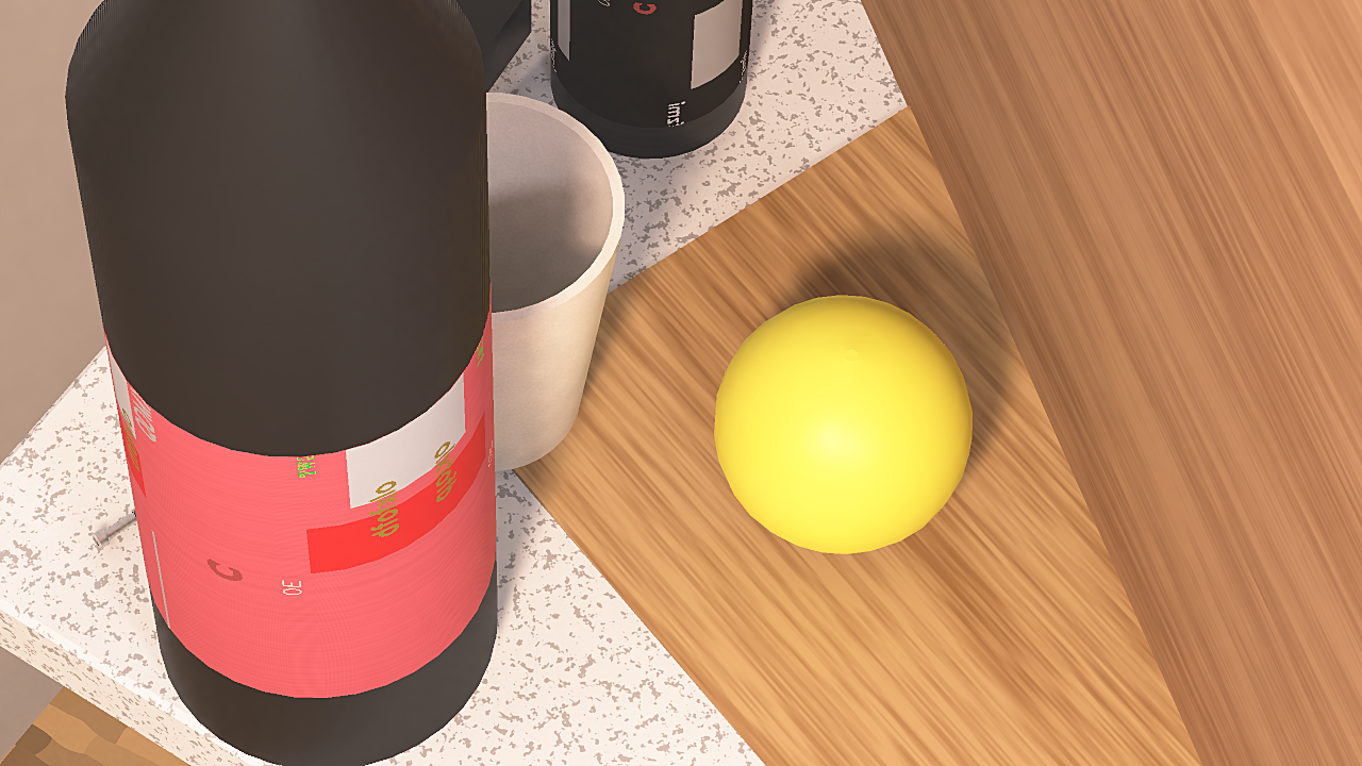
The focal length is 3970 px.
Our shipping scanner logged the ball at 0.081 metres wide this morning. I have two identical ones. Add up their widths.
0.162 metres

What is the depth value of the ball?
~1.223 metres

